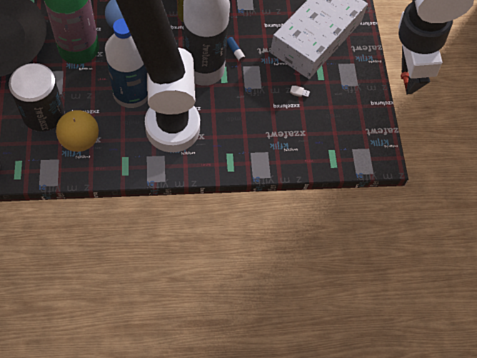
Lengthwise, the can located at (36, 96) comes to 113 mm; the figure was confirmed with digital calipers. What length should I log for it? 113 mm
